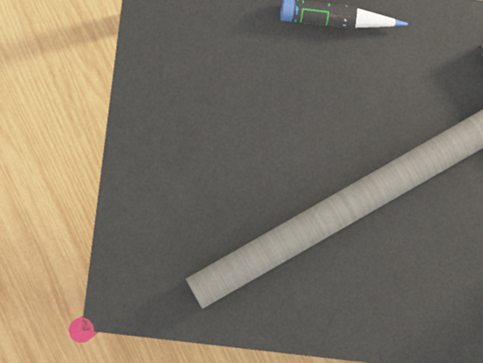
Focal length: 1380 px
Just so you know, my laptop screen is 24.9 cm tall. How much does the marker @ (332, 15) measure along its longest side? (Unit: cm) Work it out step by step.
Depth ~ 103.5 cm
Edge pixels: (281, 9), (406, 24)
Size in pixels = sqrt((406 - 281)**2 + (24 - 9)**2) = 126 px
Real size = depth * size in pixels / focal length = 103.5 * 126 / 1380 = 9.4 cm
